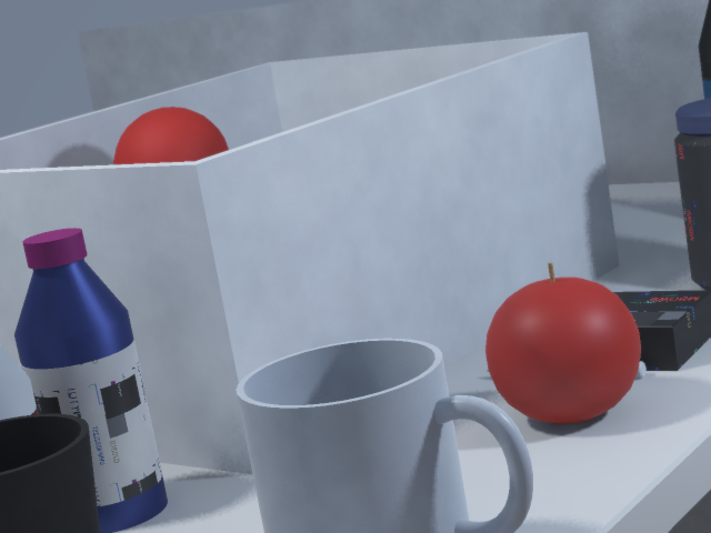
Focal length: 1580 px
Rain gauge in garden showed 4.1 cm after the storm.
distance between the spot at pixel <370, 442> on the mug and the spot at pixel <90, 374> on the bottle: 20.1 cm
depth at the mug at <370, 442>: 63 cm
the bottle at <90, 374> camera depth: 77.7 cm
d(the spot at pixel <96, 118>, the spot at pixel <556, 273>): 34.8 cm
